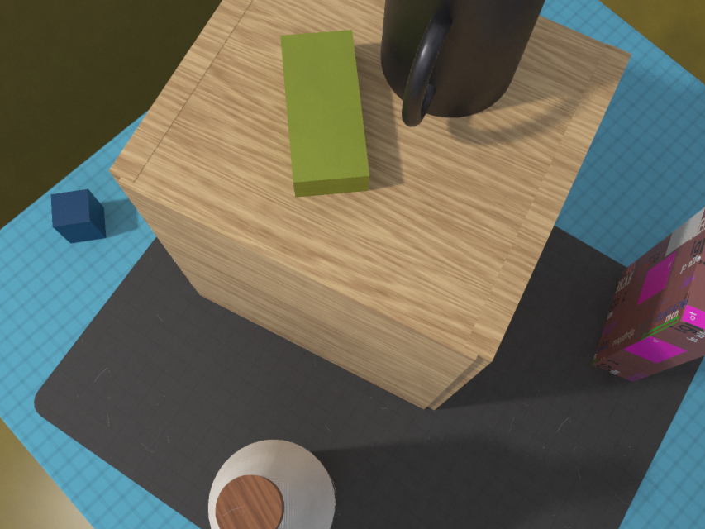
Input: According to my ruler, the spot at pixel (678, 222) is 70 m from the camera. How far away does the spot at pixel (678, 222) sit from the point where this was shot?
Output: It looks closer to 69.9 centimeters, so I'd double-check that 70 m.
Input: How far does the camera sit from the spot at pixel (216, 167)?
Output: Approx. 42.8 centimeters.
